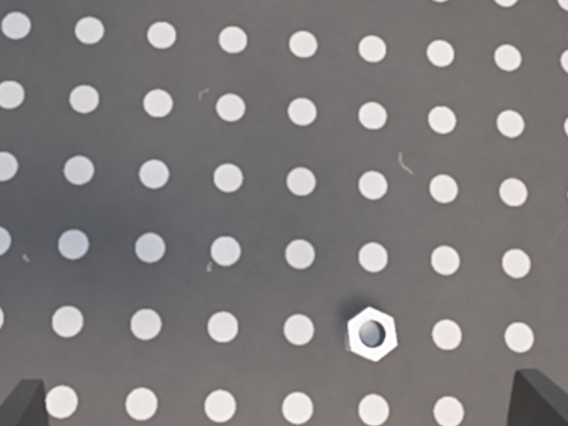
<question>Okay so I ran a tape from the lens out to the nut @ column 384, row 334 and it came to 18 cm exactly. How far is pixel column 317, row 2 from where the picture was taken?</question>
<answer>approximately 20.2 cm</answer>
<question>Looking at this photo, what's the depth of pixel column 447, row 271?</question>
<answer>approximately 19.2 cm</answer>
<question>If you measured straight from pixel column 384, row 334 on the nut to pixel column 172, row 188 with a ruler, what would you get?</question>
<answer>approximately 7.5 cm</answer>
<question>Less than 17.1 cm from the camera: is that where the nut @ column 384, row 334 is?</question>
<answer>no</answer>
